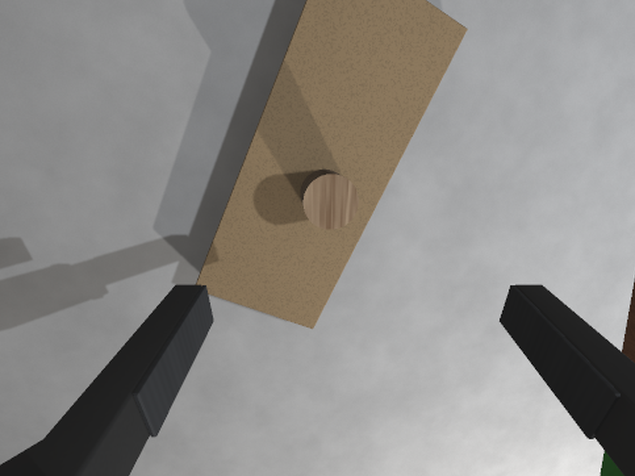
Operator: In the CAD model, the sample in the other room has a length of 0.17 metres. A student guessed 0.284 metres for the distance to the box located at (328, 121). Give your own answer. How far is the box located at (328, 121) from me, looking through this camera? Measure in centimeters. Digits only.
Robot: 21.1
